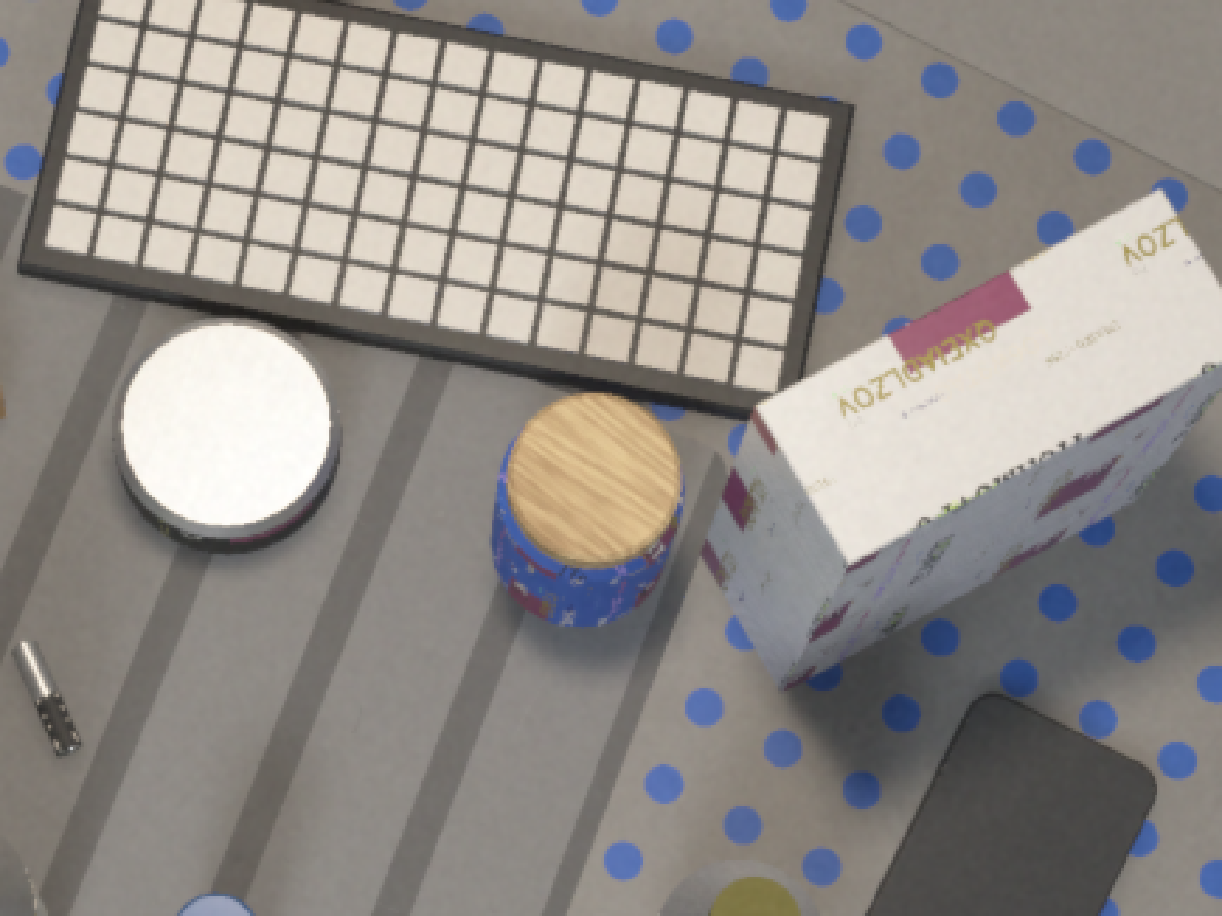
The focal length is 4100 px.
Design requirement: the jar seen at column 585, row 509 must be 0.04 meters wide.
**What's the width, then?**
0.06 meters

